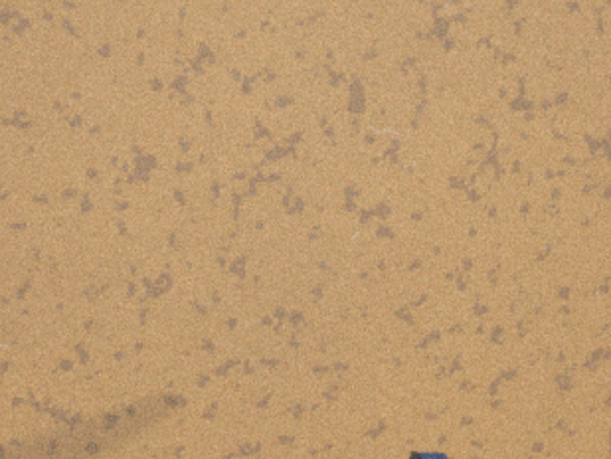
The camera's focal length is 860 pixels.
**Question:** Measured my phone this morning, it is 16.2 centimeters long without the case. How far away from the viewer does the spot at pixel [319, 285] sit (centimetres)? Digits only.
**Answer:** 21.1

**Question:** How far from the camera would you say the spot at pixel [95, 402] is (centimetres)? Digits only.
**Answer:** 19.8

